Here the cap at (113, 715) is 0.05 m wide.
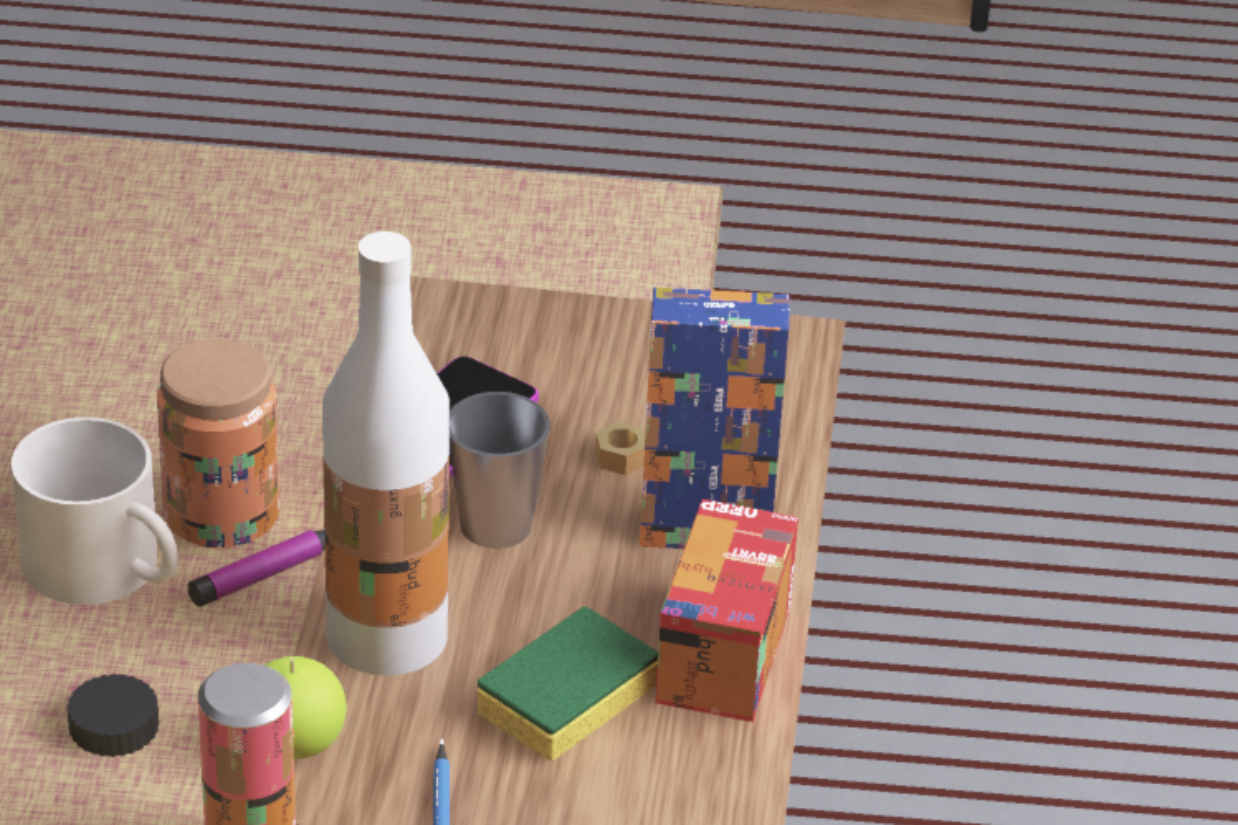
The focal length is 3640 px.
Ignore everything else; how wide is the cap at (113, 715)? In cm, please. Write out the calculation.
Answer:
True span ≈ 5.0 cm (your figure)
There's nothing to calculate: the width is 5.0 cm.
